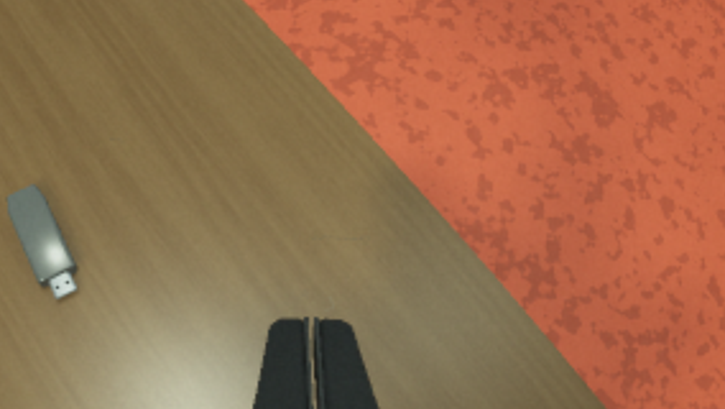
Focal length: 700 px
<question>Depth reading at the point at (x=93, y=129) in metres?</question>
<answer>approx. 0.247 m</answer>
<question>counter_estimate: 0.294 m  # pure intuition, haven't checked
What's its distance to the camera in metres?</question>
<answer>approx. 0.247 m</answer>
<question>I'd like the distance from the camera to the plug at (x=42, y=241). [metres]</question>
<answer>approx. 0.219 m</answer>
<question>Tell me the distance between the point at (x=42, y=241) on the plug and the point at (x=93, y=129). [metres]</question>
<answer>approx. 0.05 m</answer>
